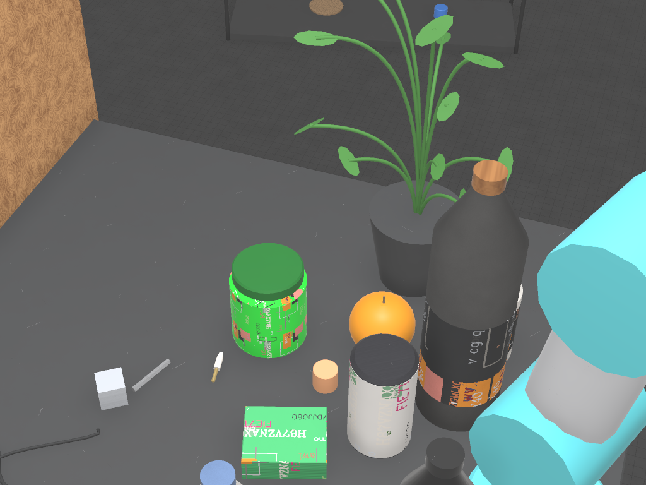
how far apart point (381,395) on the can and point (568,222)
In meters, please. 1.373 metres
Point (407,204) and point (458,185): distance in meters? 1.174 metres
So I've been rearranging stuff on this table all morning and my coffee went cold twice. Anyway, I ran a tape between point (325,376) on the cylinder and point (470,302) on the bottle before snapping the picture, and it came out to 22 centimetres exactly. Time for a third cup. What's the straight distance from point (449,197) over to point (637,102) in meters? 1.649 metres
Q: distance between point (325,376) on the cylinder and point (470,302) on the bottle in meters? 0.22 metres
